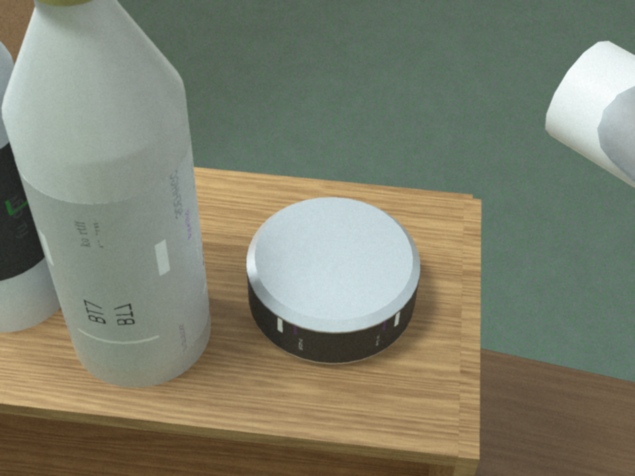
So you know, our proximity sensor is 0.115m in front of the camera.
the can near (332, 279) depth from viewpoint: 0.449m
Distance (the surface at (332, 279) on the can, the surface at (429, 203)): 0.107m
